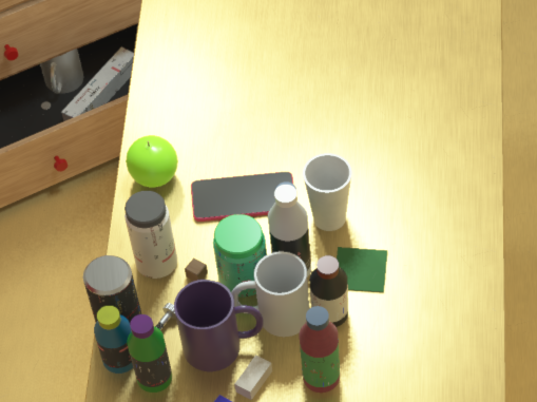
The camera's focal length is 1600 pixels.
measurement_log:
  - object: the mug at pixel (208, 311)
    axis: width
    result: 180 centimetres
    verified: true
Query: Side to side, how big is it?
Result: It looks closer to 12 centimetres, so I'd double-check that 180 centimetres.
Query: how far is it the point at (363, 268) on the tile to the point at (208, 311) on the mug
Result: 24 centimetres
